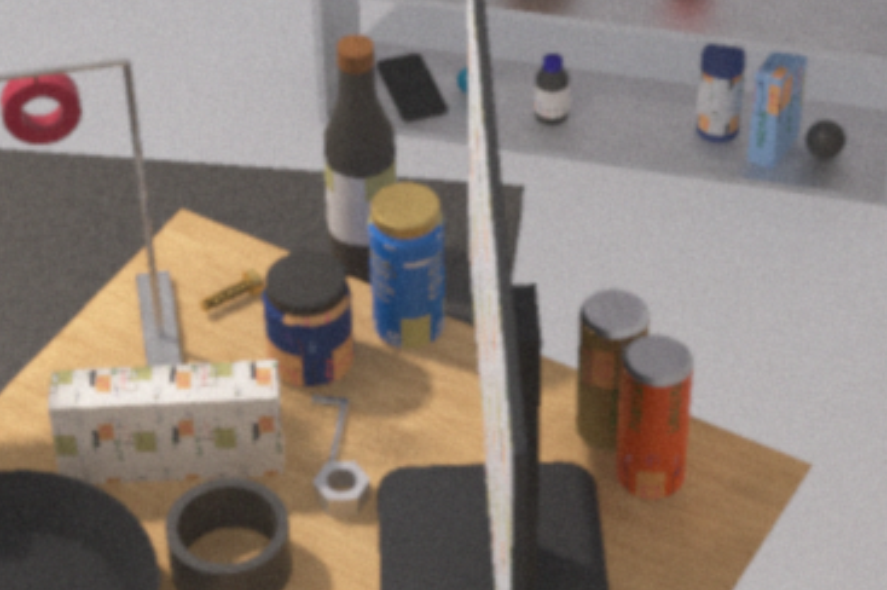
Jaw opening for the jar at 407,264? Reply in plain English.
Around 0.06 meters across.
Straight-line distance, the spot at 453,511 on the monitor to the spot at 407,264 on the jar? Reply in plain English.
Close to 0.2 meters.
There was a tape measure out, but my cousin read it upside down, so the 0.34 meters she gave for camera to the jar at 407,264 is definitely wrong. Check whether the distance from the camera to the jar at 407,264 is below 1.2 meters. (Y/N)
N
